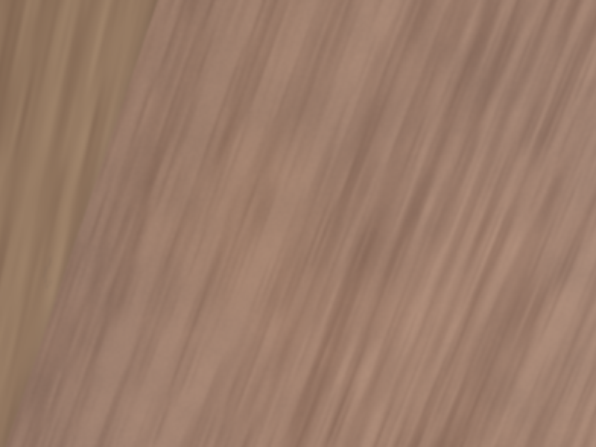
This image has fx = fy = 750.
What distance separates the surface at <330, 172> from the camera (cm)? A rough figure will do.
23

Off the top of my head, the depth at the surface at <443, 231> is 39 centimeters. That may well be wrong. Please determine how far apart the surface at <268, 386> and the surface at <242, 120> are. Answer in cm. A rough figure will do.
8

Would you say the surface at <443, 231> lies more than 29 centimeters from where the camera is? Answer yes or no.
no

